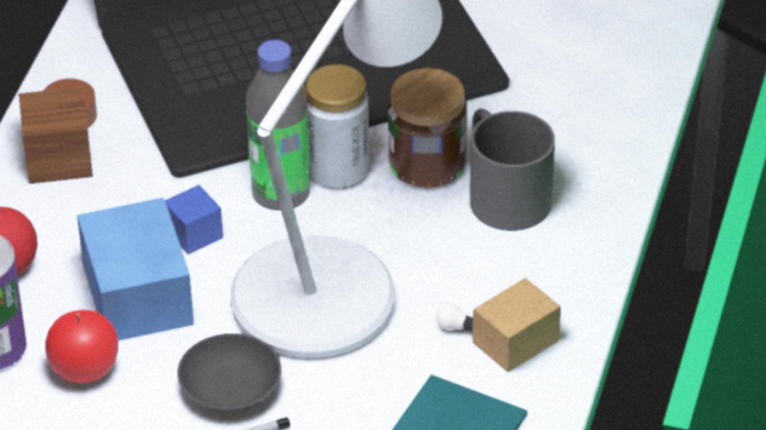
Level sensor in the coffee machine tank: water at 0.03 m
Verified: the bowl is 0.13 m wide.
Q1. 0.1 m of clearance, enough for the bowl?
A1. no

